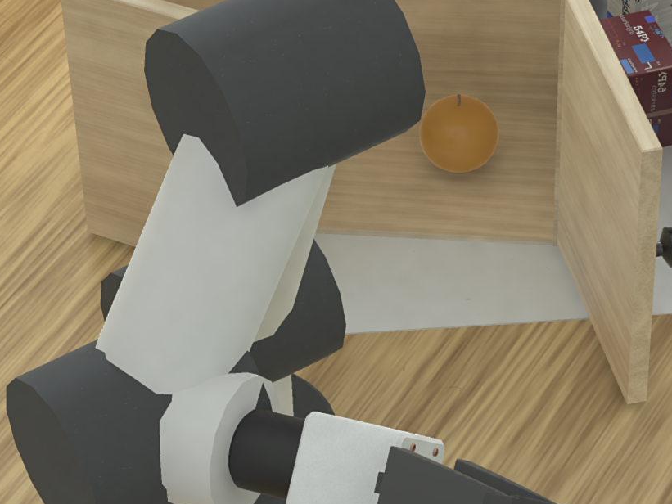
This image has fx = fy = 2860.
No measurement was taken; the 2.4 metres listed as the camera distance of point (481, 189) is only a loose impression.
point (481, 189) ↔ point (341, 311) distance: 0.34 metres
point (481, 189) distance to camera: 2.14 metres
